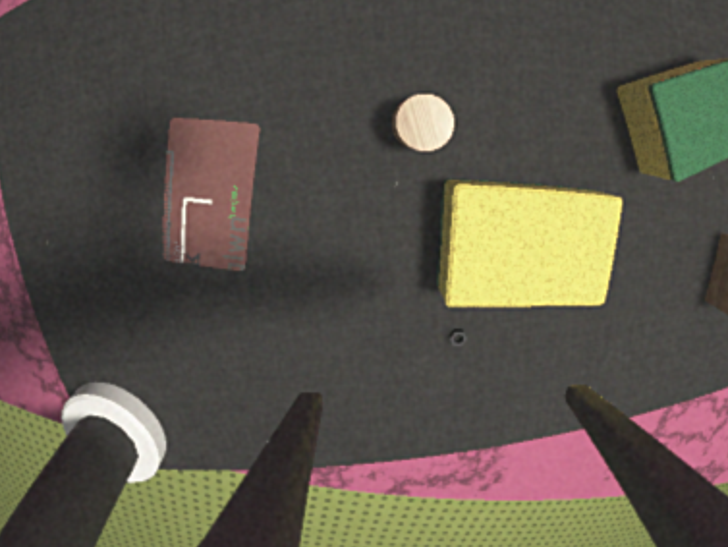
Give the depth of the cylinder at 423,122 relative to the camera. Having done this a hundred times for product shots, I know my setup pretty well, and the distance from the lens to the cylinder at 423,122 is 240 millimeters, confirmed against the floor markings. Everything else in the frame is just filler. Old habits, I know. 240 millimeters
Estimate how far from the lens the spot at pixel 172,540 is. about 1896 millimeters
